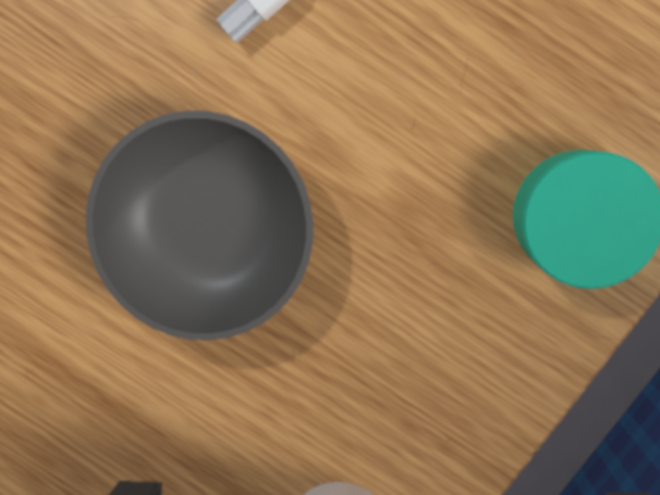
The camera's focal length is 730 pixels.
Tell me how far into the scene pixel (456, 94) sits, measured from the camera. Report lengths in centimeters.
About 30.9 cm.
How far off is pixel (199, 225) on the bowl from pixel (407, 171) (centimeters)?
It comes to 9.5 cm.
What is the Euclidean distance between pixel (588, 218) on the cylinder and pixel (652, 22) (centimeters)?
It comes to 8.6 cm.
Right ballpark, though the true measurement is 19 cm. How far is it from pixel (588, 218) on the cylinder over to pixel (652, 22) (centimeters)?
I get 19 cm.
